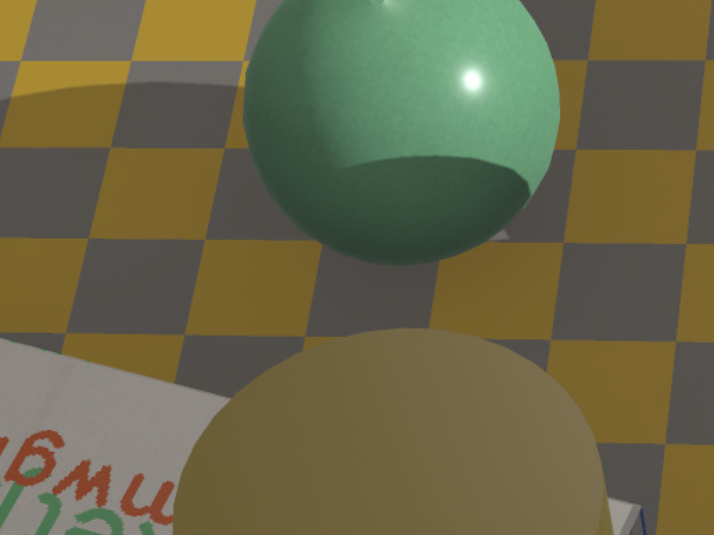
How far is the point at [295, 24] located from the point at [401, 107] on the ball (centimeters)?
~1.9 centimeters.
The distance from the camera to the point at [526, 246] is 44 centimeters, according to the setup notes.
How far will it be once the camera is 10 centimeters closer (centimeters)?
34 centimeters.
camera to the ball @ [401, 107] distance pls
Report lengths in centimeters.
~41.2 centimeters.
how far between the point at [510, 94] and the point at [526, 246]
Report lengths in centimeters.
~2.9 centimeters.
